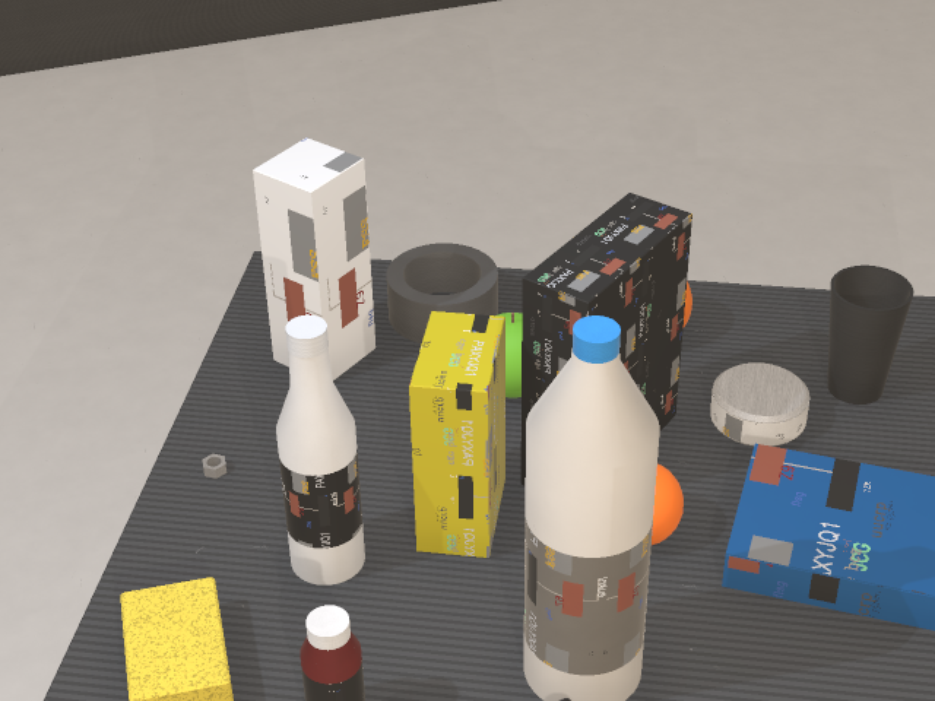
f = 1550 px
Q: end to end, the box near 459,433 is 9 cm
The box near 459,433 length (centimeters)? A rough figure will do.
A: 9 cm
